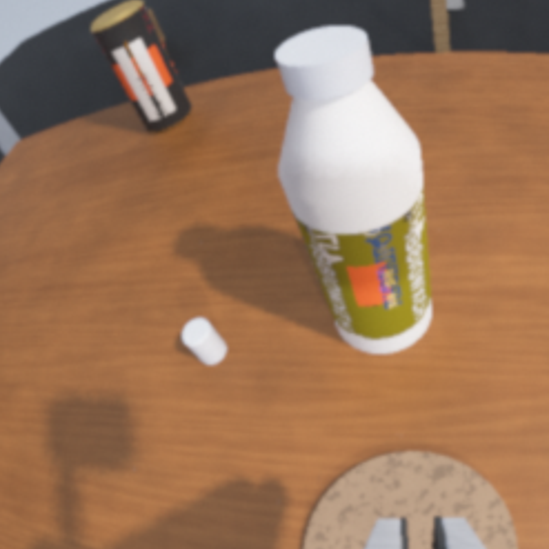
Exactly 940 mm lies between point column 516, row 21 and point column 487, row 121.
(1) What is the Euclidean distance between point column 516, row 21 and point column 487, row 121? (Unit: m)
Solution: 0.94m.
